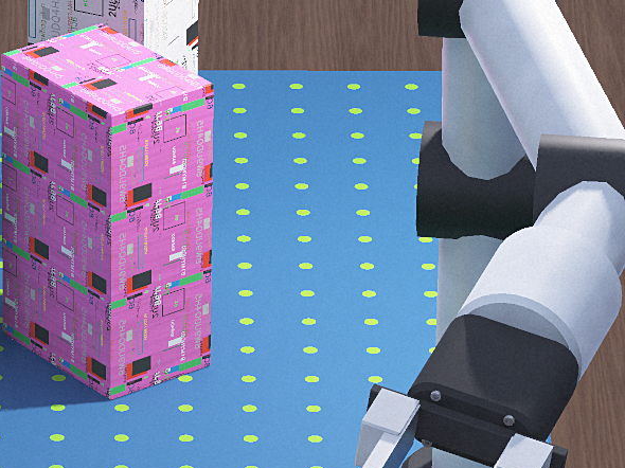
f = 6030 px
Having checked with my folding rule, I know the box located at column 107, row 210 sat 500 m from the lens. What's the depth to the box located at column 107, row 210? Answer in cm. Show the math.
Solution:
500 m can't be right, so I'll go by the picture.
Physical size: about 11.7 cm
Opposite edges: (2, 211), (211, 211)
Apparent size = 211 - 2 = 209 px
Distance = focal length * physical size / apparent size = 6030 * 11.7 / 209 = 337.6 cm
